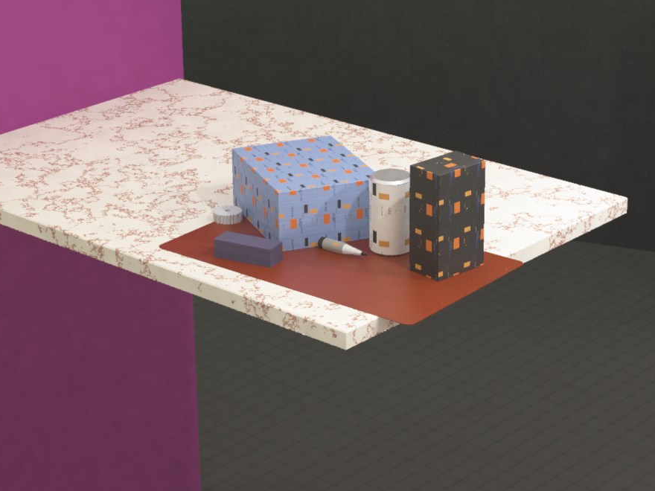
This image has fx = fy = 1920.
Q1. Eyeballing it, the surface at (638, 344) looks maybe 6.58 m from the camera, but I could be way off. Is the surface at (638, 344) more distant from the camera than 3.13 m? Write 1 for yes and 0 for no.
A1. 1

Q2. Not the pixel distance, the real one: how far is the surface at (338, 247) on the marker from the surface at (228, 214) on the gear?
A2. Approximately 0.22 m.

